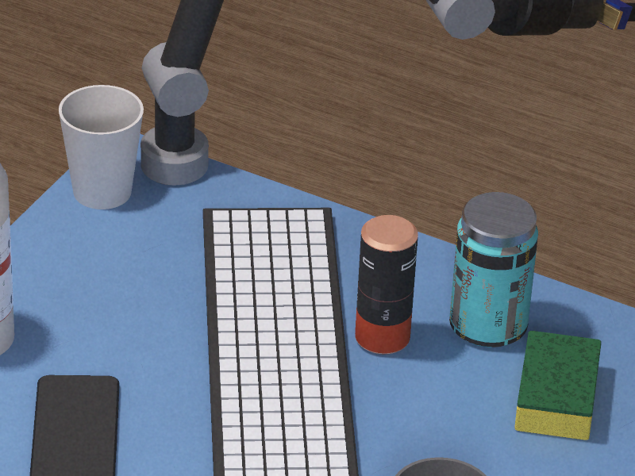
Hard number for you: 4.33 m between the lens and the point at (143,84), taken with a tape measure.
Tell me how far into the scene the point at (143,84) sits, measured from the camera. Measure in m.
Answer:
4.33 m
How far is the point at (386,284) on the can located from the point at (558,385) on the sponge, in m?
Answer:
0.19 m
